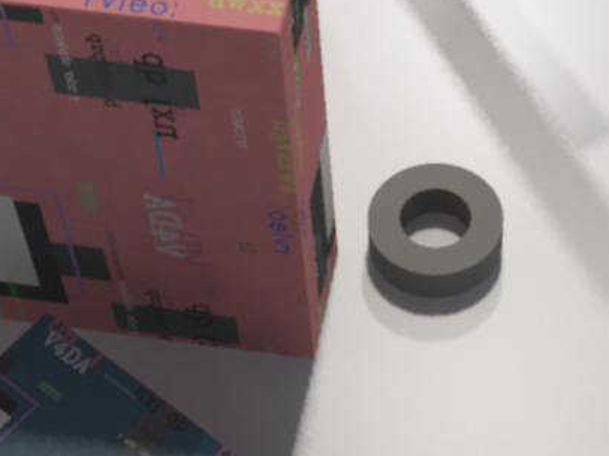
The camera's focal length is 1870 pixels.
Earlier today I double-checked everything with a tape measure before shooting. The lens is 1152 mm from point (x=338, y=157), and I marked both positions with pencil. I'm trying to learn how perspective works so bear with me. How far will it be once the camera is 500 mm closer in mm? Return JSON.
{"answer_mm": 652}
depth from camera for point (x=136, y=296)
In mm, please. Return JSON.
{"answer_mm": 1050}
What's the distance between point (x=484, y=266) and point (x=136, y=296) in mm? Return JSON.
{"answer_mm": 199}
